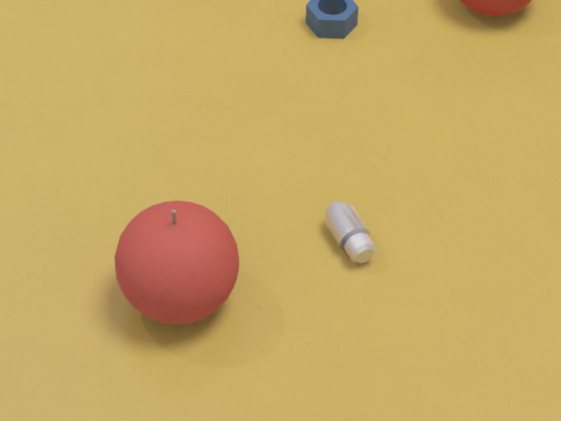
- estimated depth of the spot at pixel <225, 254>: 29 in
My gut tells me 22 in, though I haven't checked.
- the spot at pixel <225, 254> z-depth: 29 in
